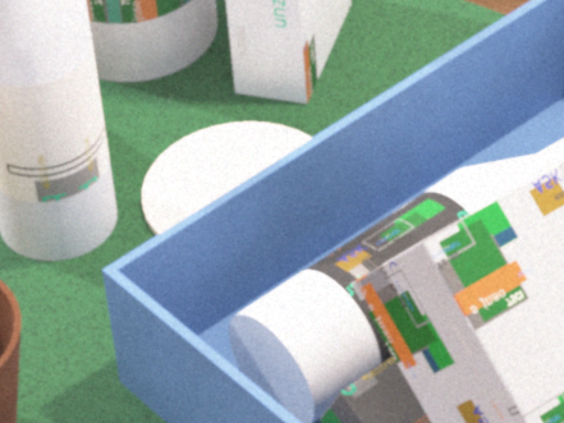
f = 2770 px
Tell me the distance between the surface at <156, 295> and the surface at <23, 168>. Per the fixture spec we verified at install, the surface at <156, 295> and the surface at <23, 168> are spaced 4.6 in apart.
4.6 in

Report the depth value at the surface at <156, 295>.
59.6 in

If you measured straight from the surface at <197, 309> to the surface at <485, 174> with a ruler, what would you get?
6.9 in

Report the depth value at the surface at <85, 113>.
61.2 in

